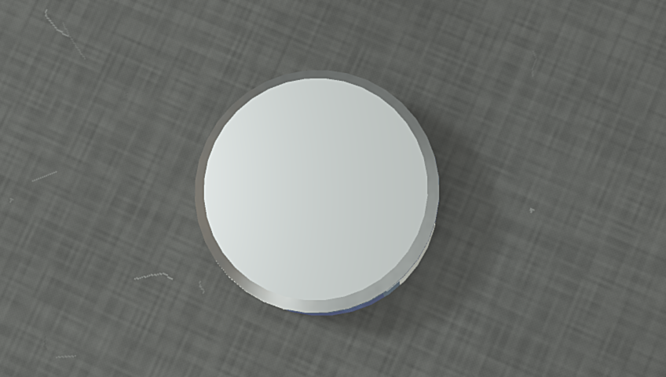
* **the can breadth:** 84 millimetres.
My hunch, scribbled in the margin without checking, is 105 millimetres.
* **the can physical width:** 84 millimetres.
